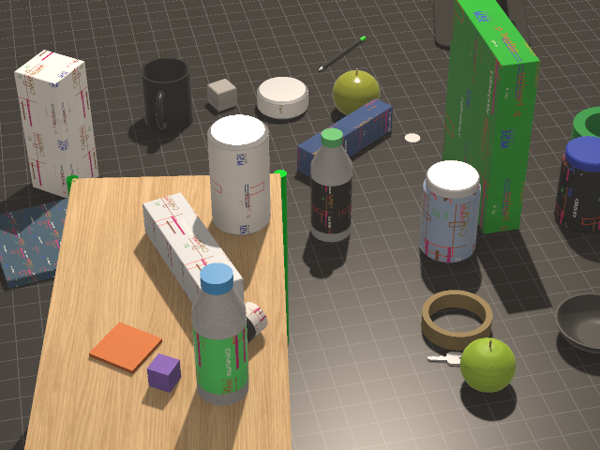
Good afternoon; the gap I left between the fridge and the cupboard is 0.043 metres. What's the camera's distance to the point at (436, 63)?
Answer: The camera is separated from the point at (436, 63) by 2.25 metres.
